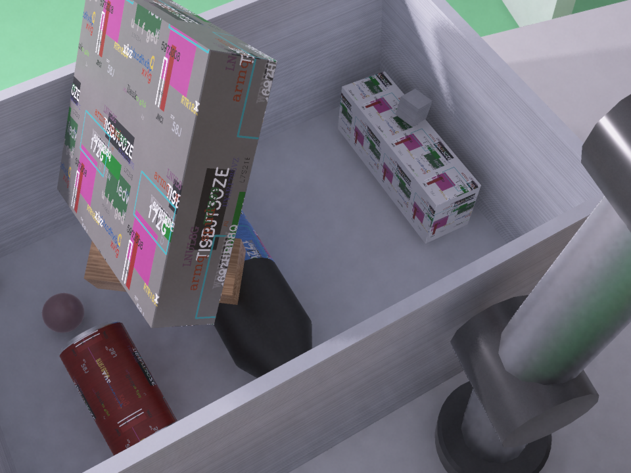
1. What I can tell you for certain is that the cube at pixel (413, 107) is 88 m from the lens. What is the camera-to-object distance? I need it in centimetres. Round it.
It looks closer to 88 centimetres, so I'd double-check that 88 m.
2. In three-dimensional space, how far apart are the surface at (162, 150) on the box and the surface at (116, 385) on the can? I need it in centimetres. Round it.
roughly 26 centimetres
